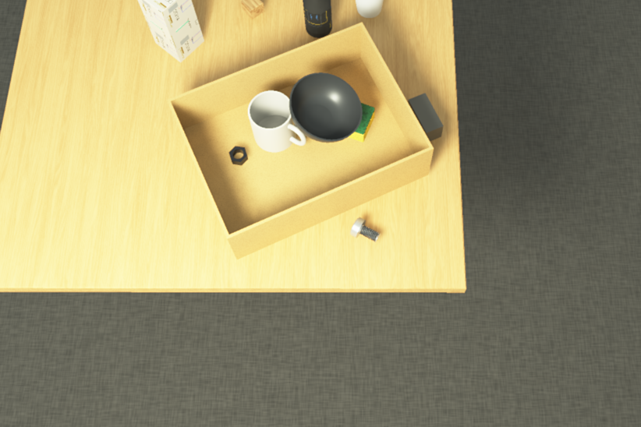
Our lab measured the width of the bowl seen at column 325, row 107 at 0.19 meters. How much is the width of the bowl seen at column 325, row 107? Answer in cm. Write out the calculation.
Physical span = 19.0 cm (your figure)
No estimate is needed, so the answer is 19.0 cm.
